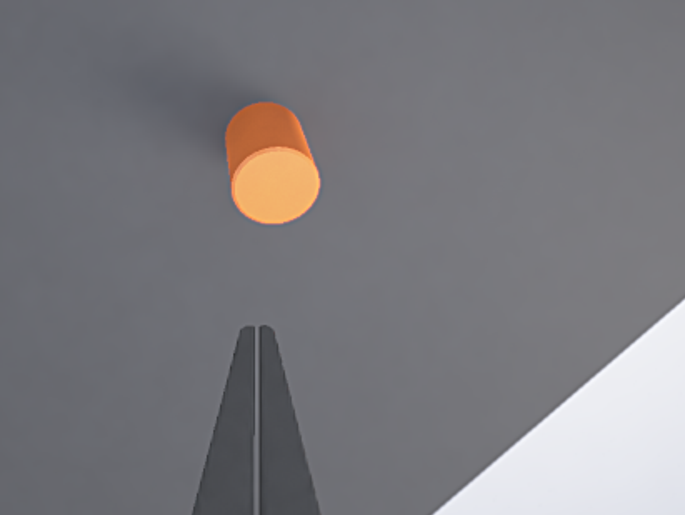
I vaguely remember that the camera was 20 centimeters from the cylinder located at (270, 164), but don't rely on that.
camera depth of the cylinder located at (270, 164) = 23 centimeters
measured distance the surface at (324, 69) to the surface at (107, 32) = 8.8 centimeters
